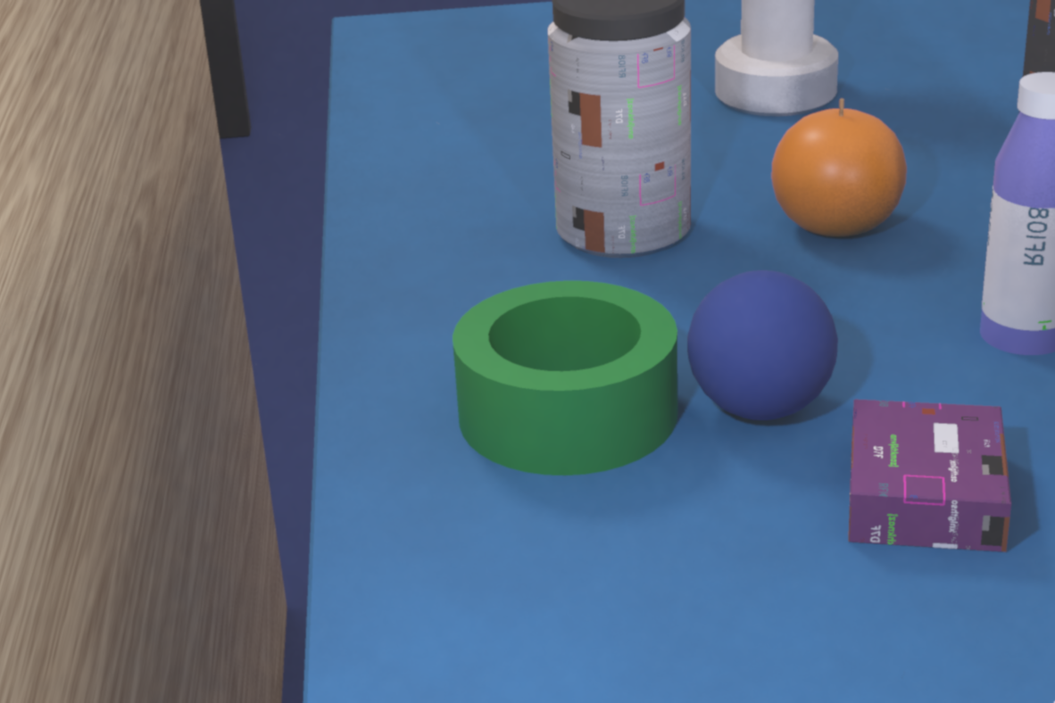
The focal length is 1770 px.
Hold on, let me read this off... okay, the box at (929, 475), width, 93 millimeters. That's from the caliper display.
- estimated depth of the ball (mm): 1142
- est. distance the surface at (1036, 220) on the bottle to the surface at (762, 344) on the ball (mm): 225
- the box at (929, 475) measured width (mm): 93
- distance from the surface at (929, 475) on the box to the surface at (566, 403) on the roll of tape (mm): 230
